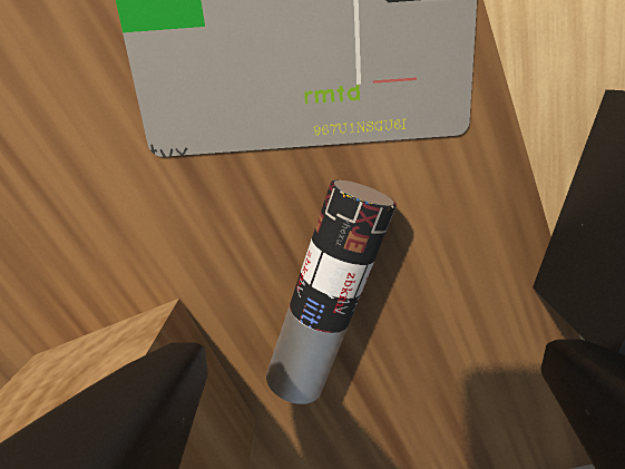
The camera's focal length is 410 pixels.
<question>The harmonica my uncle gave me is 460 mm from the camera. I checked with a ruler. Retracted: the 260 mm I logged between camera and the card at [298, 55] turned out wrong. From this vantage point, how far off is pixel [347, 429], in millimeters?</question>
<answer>150</answer>
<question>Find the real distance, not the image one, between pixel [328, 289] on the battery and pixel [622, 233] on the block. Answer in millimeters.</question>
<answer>71</answer>
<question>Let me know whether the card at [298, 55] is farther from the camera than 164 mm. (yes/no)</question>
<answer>No</answer>
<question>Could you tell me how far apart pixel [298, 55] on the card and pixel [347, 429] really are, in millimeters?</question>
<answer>126</answer>
